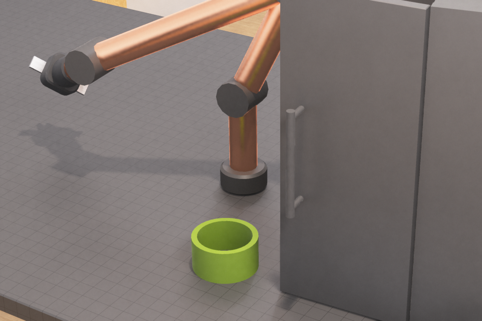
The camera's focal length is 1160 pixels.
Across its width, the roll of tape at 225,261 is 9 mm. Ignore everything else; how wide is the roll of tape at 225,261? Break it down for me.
9 mm can't be right, so I'll go by the picture.
Depth ~ 156.8 cm
Edges: (191, 250), (258, 250)
Size in the image = 258 - 191 = 67 px
Physical size = depth * size in the image / focal length = 156.8 * 67 / 1160 = 9.1 cm
